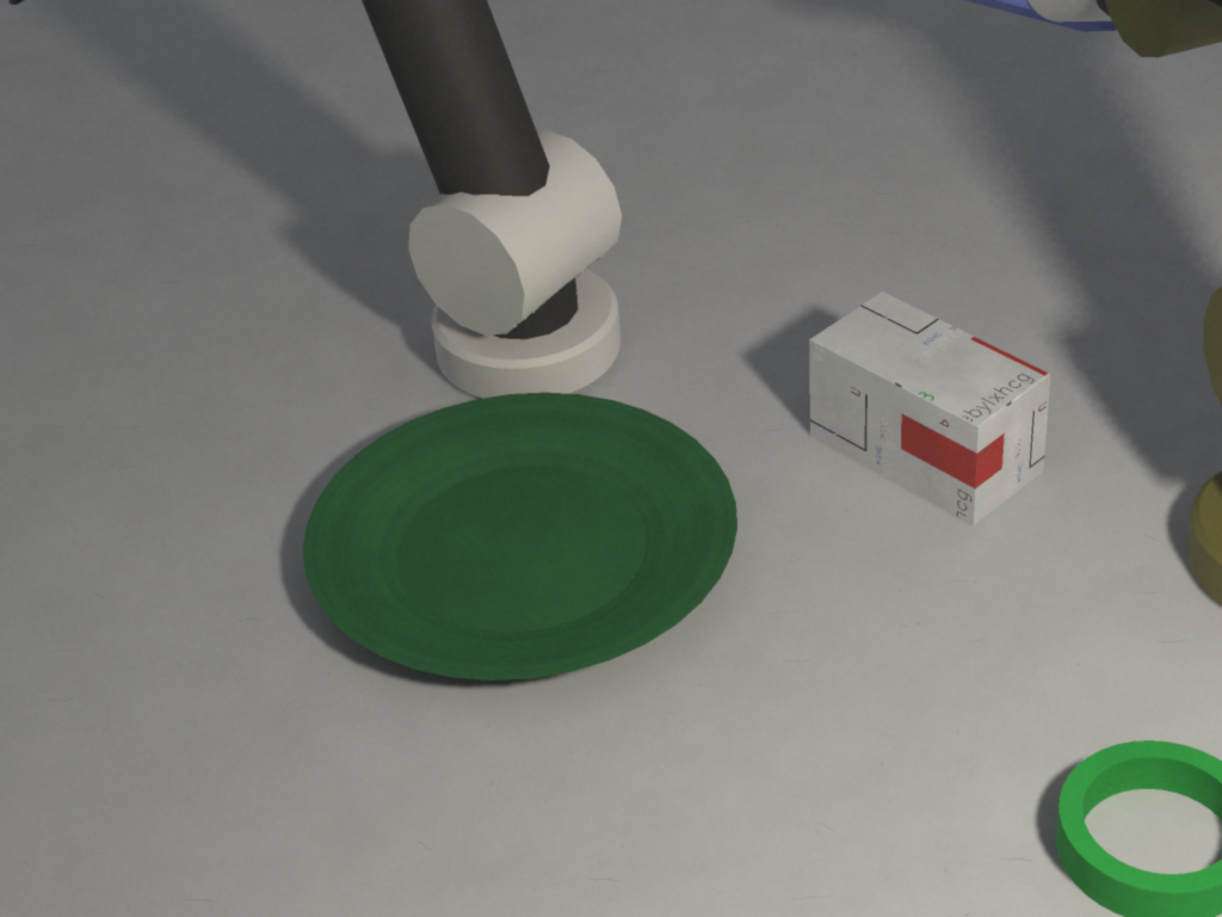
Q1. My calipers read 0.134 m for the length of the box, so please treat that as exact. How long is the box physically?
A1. 0.134 m

